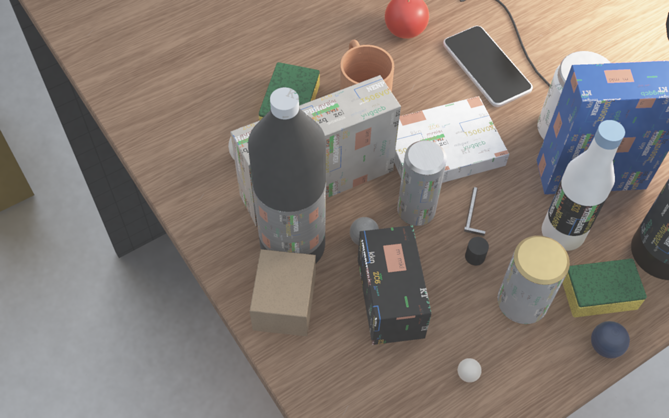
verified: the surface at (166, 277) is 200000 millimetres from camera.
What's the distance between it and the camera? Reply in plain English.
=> I think there's been a mix-up: it looks like 2195 millimetres, not 200000 millimetres.
